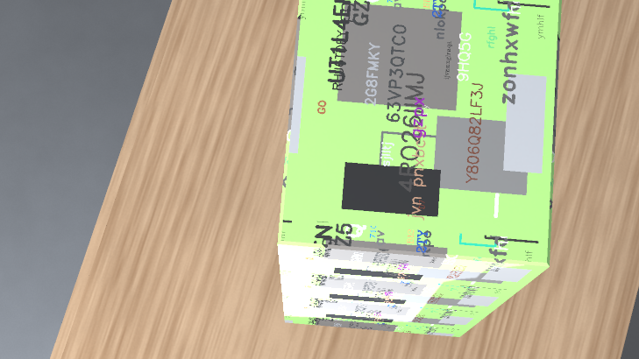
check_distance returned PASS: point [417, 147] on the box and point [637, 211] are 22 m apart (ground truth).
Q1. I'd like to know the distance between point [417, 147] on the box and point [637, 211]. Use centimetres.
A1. 22 m can't be right. It looks like about 22.4 cm.

